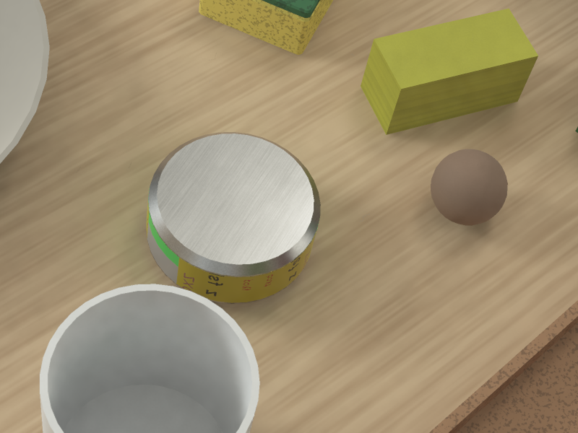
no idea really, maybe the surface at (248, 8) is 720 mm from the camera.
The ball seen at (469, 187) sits 638 mm from the camera.
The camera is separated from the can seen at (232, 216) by 610 mm.
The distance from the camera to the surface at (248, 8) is 702 mm.
